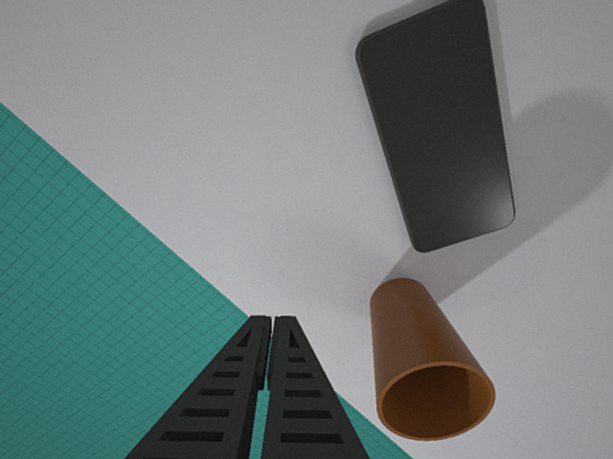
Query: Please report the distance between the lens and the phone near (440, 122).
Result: 9.5 inches
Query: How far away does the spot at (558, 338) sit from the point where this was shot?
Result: 13.2 inches
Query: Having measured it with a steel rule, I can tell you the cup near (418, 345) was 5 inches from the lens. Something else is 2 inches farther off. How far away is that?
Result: 7 inches
